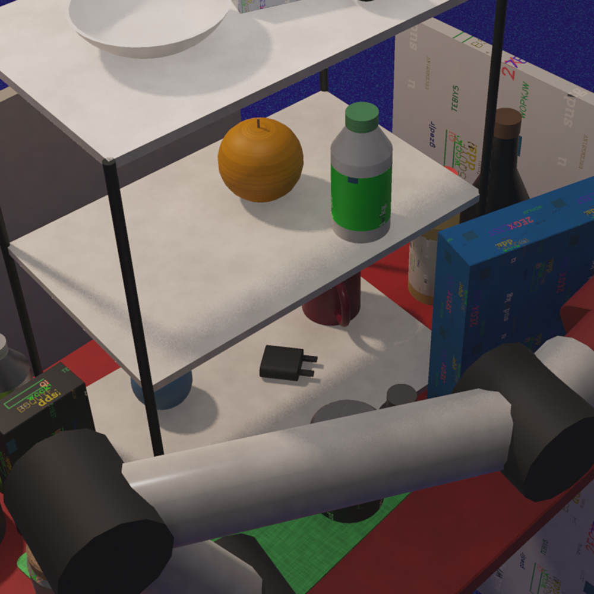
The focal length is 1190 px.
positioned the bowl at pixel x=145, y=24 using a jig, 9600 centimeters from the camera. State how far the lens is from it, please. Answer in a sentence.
I think there's been a mix-up: it looks like 96.6 centimeters, not 9600 centimeters.
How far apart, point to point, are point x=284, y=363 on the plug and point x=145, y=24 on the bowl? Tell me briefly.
About 47.3 centimeters apart.
